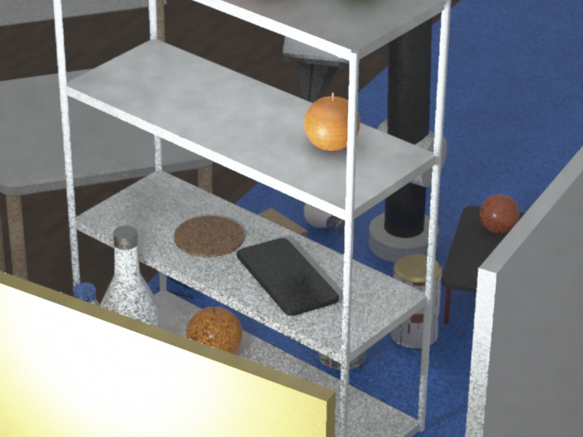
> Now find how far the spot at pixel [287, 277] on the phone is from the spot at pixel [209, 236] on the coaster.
0.14 meters
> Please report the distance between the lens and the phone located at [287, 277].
2.28 meters
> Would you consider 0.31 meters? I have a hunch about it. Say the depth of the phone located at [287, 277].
2.28 meters
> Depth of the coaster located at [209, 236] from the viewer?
2.36 meters
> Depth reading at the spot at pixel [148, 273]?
3.96 meters
